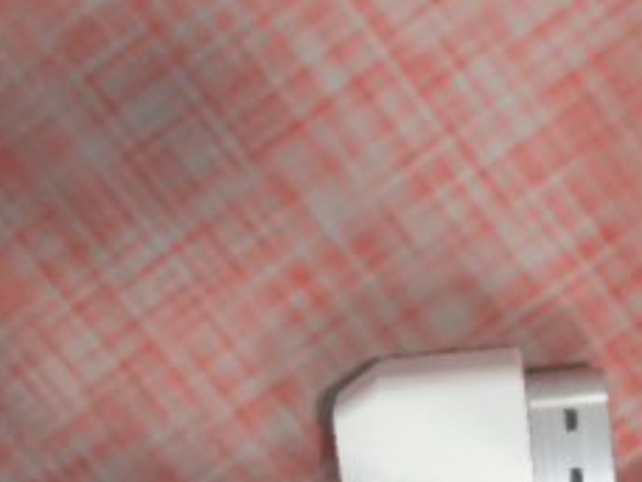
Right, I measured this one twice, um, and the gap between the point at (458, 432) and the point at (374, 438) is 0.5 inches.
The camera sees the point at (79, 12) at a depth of 7.8 inches.
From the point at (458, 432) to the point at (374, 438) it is 0.5 inches.
